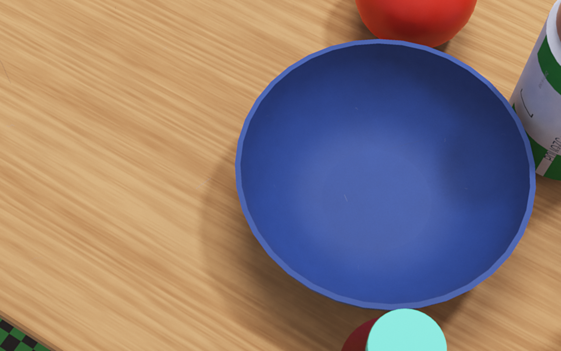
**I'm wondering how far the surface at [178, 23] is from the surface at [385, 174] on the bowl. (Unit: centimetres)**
Measured in 3D, the distance from the surface at [385, 174] on the bowl to the surface at [178, 23] is 17.3 cm.

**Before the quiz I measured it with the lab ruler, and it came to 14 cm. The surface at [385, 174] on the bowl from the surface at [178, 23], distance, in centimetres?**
The Euclidean distance from the surface at [385, 174] on the bowl to the surface at [178, 23] measures 14 cm.

